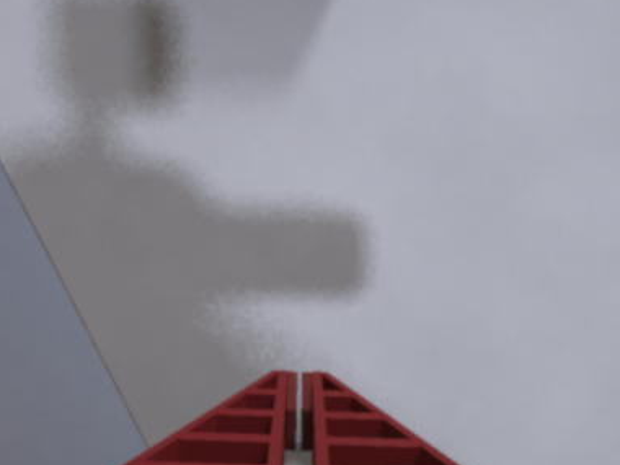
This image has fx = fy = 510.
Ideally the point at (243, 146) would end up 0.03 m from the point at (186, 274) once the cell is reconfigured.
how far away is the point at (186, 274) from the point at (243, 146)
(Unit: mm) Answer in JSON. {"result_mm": 60}
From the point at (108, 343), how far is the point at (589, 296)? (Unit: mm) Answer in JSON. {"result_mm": 207}
